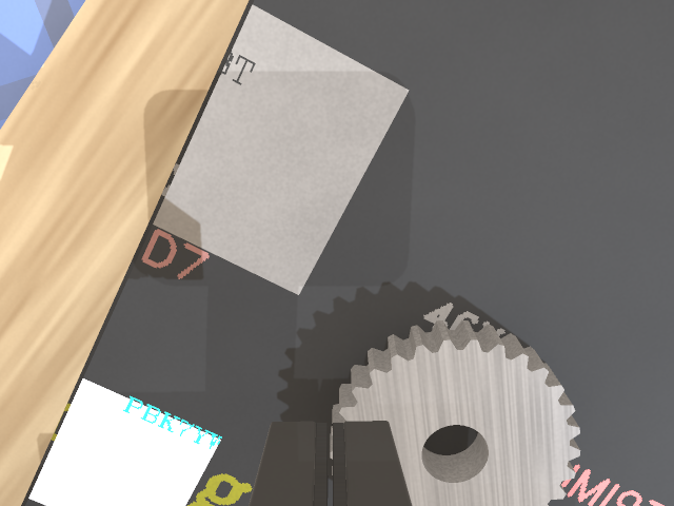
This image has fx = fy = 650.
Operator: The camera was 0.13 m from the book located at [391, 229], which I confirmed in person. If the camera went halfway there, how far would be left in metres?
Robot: 0.065 m.
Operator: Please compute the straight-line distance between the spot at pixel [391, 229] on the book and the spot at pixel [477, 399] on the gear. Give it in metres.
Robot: Roughly 0.038 m.
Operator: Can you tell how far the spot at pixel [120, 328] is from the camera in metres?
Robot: Roughly 0.136 m.
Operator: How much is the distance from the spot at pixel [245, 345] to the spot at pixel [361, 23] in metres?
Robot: Roughly 0.068 m.
